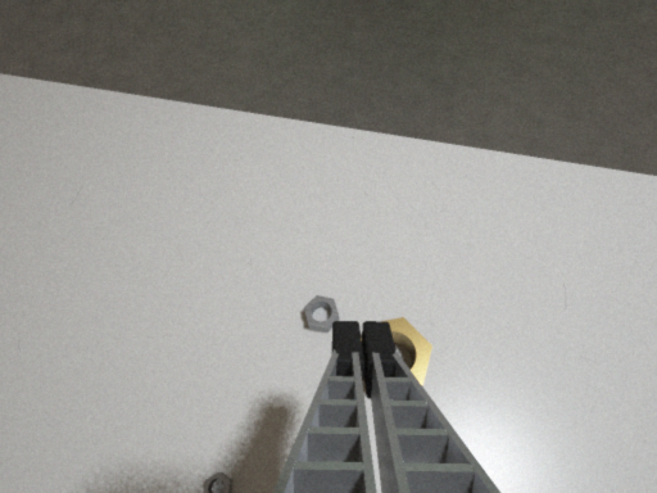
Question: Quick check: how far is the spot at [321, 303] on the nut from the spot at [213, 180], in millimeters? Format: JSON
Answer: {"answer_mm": 136}

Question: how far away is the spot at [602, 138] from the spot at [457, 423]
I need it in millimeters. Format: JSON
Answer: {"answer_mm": 1158}

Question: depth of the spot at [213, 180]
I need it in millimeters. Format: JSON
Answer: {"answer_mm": 327}

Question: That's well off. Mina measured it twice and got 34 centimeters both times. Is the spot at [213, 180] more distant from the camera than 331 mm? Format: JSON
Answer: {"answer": true}

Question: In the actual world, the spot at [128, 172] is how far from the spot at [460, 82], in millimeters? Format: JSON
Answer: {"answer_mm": 1186}

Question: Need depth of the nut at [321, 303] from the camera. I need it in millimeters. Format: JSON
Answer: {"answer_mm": 276}

